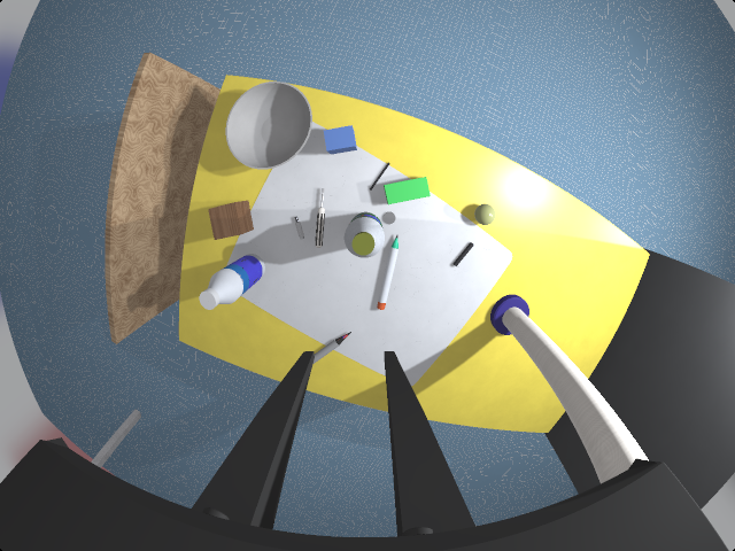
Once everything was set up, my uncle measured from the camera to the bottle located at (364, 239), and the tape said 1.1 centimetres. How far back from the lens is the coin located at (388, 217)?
51 centimetres
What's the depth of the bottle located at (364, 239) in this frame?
Roughly 37 centimetres. The 1.1 centimetres figure must have the wrong number or unit.
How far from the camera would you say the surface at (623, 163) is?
104 centimetres
